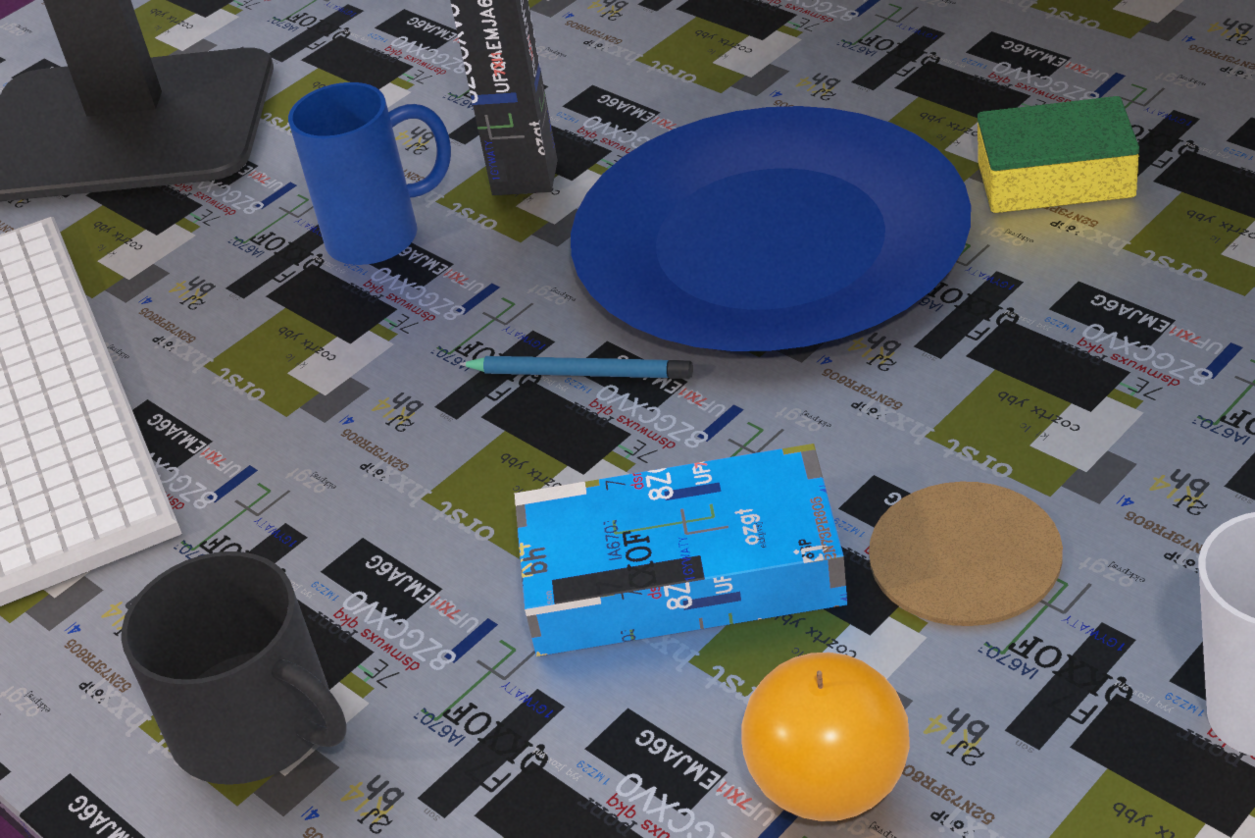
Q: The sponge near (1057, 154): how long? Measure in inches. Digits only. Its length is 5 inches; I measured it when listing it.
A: 5
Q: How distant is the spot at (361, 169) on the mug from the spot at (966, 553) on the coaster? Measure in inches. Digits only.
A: 23.9
